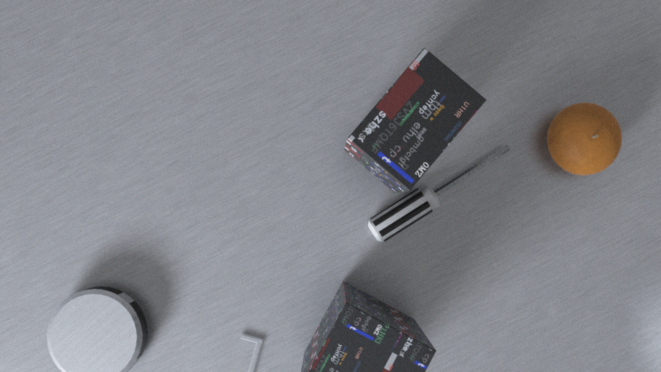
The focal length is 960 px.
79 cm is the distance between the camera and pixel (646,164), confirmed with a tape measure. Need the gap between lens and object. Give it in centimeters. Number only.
79
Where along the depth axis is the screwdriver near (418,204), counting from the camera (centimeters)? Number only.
76.8
